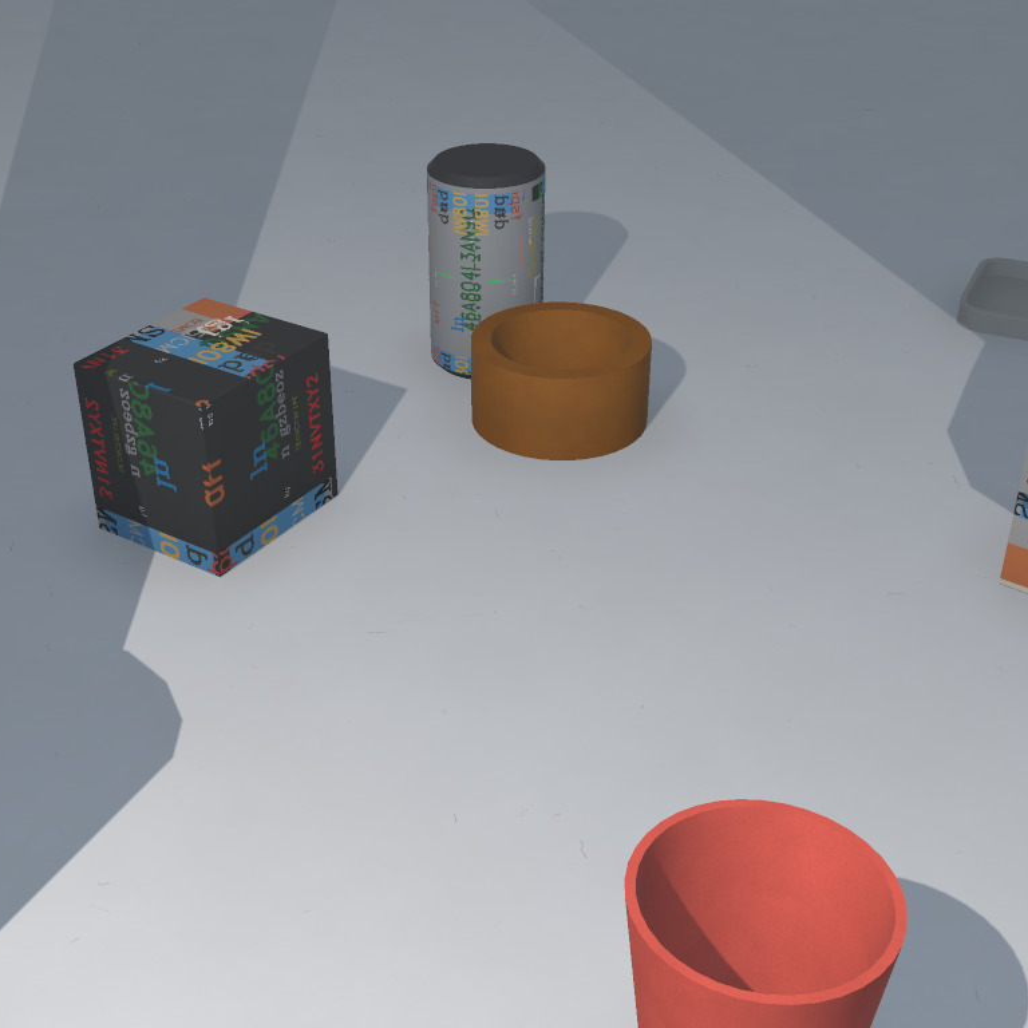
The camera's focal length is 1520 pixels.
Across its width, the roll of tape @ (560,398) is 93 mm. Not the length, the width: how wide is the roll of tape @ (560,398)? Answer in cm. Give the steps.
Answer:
Actual size ≈ 9.3 cm, as given
No estimate is needed, so the answer is 9.3 cm.
